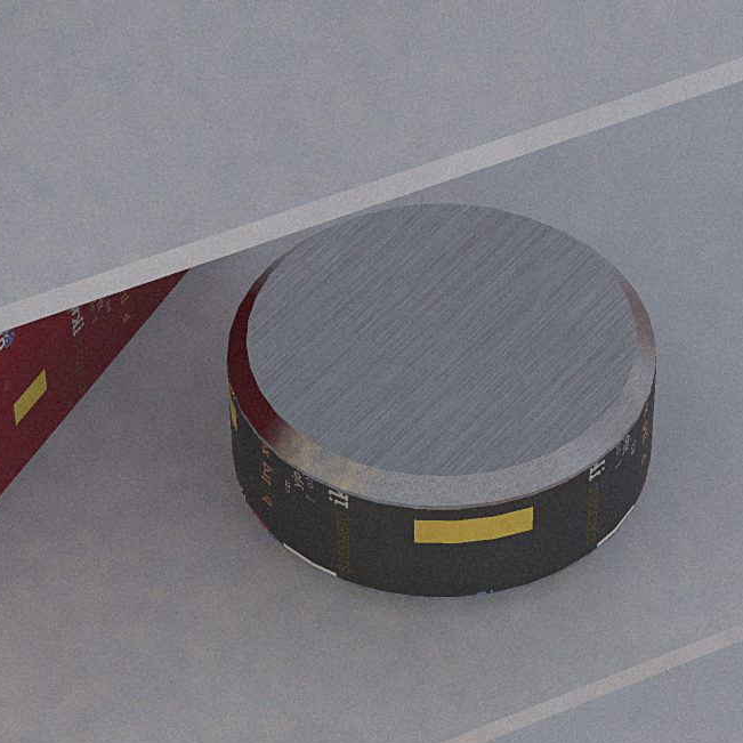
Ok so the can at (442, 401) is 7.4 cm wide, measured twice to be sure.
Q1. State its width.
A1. 7.4 cm

